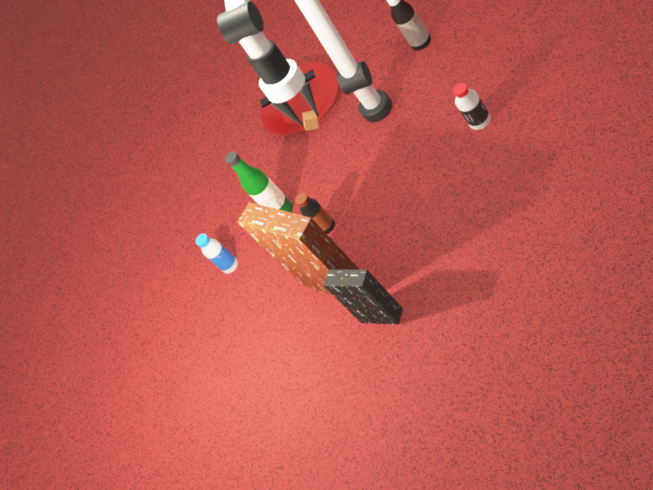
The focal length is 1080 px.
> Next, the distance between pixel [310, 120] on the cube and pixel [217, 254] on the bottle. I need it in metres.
~0.51m
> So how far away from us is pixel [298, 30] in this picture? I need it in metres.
~2.9m
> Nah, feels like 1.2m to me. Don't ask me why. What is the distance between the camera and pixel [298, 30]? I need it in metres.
~2.9m
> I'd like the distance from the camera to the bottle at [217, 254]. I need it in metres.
~2.51m
